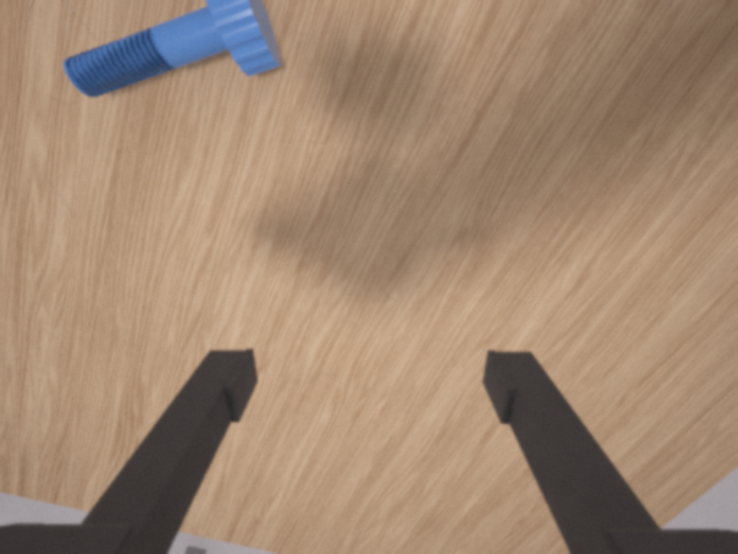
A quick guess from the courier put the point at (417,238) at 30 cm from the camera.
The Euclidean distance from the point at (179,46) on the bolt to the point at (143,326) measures 21 cm.
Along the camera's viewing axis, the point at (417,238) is 25 cm out.
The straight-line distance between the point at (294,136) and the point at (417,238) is 11 cm.
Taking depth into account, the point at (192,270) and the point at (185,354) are 8 cm apart.
